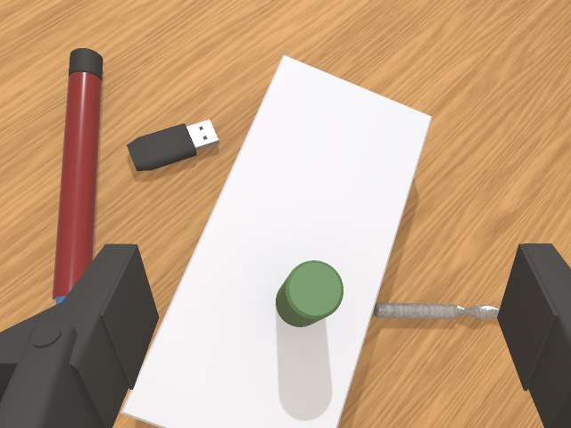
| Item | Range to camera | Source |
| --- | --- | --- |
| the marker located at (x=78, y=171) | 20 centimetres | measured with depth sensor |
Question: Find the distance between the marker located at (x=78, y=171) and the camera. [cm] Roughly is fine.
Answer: The distance between the lens and the marker located at (x=78, y=171) is 20 centimetres.

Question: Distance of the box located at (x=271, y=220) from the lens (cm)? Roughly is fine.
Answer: Measured from the camera, the box located at (x=271, y=220) is 18 centimetres away.

